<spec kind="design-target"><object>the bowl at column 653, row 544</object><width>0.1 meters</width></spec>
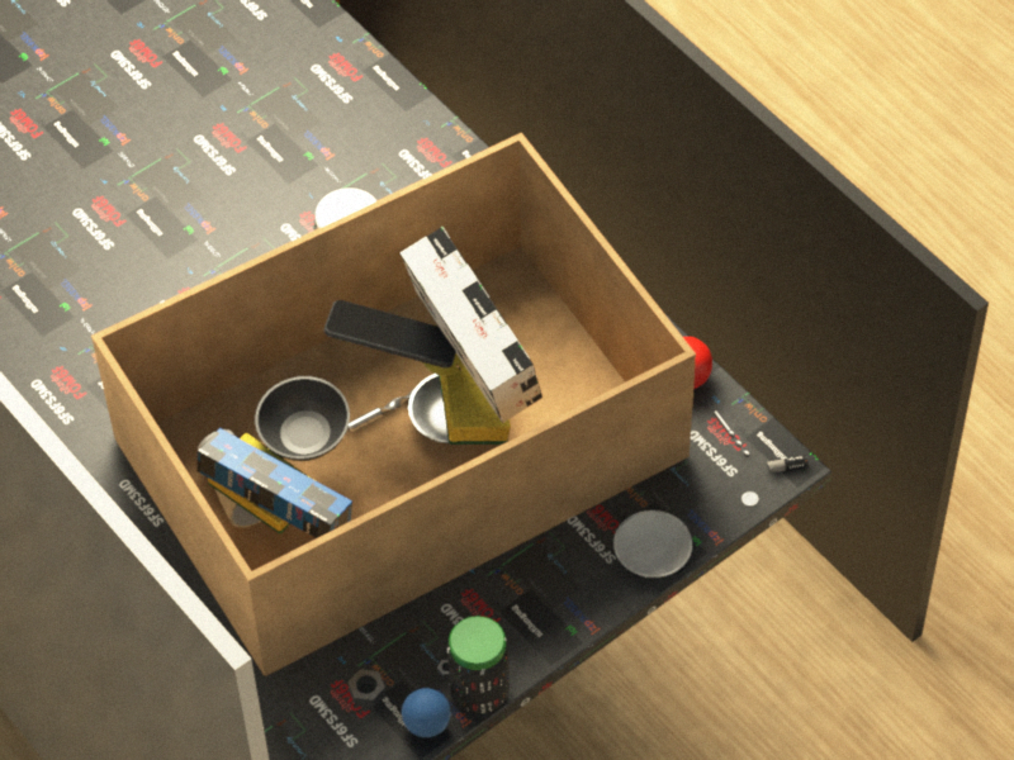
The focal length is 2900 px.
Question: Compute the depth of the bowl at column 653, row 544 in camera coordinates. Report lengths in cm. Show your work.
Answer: Physical span ~ 9.4 cm
Edges: (614, 544), (691, 544)
Apparent span = 691 - 614 = 77 px
Distance = focal length * physical span / apparent span = 2900 * 9.4 / 77 = 354.0 cm
